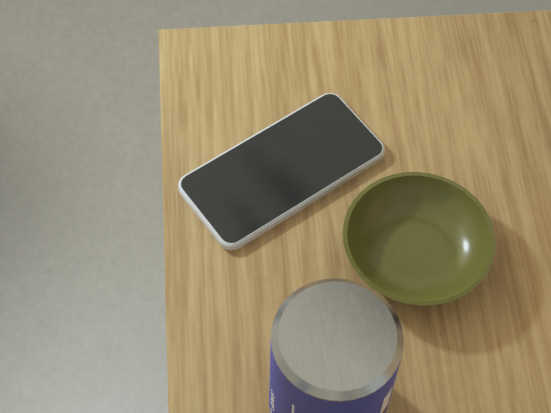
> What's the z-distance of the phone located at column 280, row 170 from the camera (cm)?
77.8 centimeters
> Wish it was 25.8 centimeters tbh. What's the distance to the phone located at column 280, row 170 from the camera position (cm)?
77.8 centimeters
